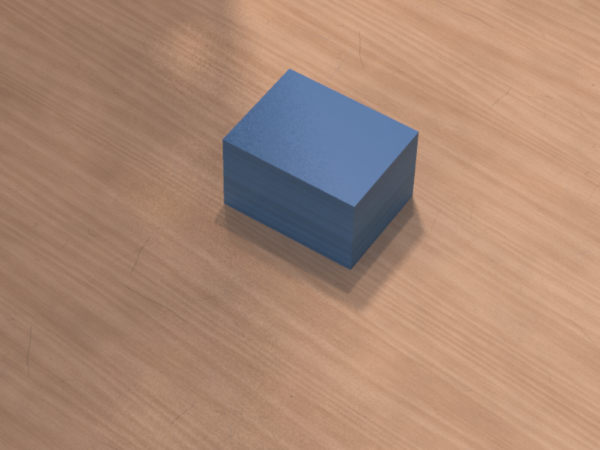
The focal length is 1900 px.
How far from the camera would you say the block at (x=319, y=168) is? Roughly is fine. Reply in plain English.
Seen from the camera, the block at (x=319, y=168) lies at a depth of 68 centimetres.
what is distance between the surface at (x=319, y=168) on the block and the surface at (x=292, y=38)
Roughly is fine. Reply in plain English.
The 3D distance between the surface at (x=319, y=168) on the block and the surface at (x=292, y=38) comes to 11 centimetres.
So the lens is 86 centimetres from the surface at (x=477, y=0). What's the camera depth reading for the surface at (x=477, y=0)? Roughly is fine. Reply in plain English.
Along the camera's viewing axis, the surface at (x=477, y=0) is 86 centimetres out.
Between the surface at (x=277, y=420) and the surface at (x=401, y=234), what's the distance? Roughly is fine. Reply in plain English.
A straight line from the surface at (x=277, y=420) to the surface at (x=401, y=234) would be 10 centimetres long.
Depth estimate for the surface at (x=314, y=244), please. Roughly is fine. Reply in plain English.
The range from the camera to the surface at (x=314, y=244) is 76 centimetres.
